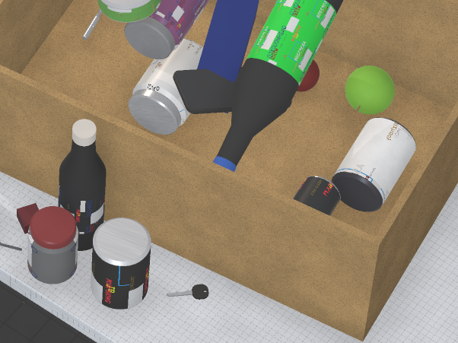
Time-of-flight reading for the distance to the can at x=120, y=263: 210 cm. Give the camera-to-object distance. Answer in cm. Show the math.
Depth = 210.0 cm (your figure)
Answer: 210.0 cm
